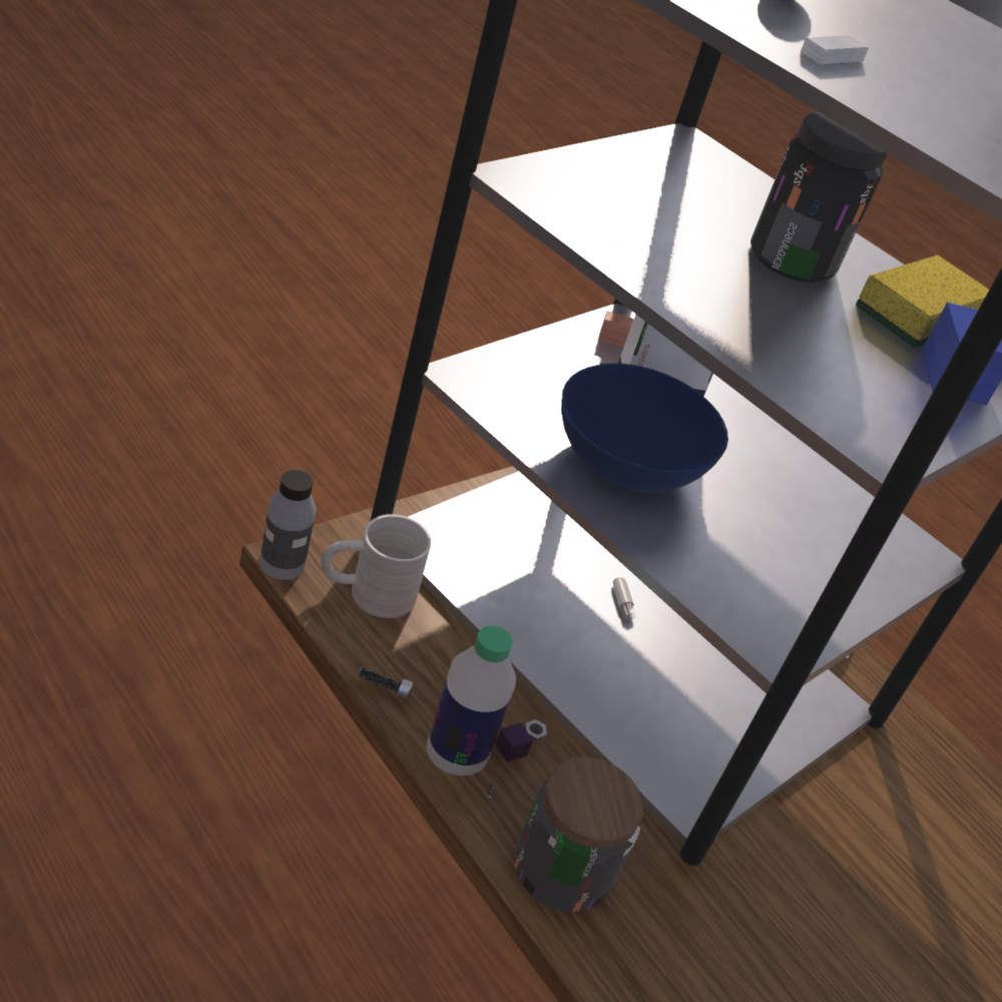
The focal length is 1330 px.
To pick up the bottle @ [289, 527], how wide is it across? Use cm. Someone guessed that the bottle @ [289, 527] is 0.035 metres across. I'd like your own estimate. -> 4.4
